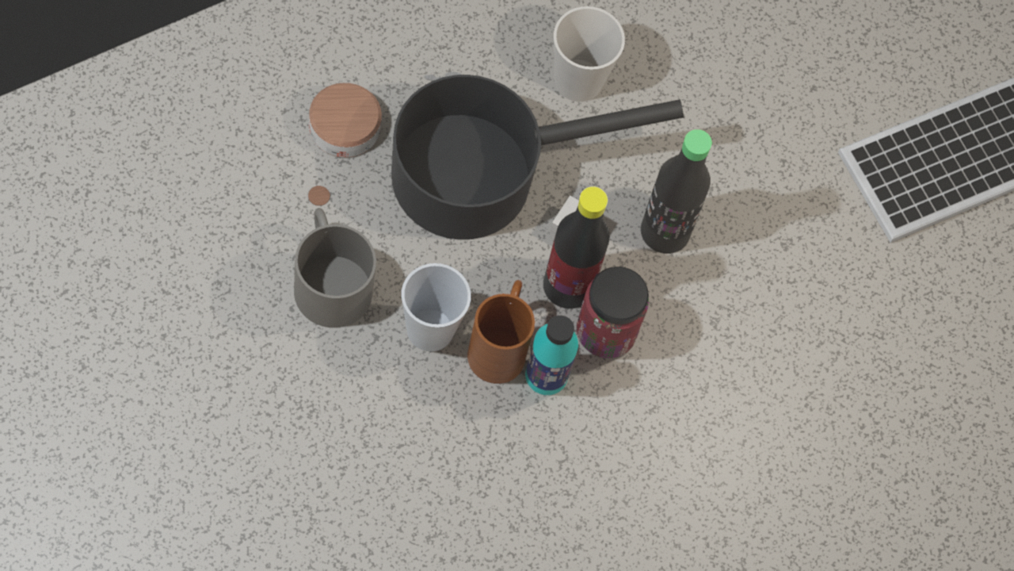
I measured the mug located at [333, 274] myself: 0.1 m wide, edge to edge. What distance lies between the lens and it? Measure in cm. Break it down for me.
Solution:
Physical span = 10.0 cm (given)
Endpoints: (295, 264), (375, 273)
Span in the image = sqrt((375 - 295)^2 + (273 - 264)^2) = 81 px
Focal length: about 2440 px
Depth = focal length * physical span / span in the image = 2440 * 10.0 / 81 = 301.2 cm
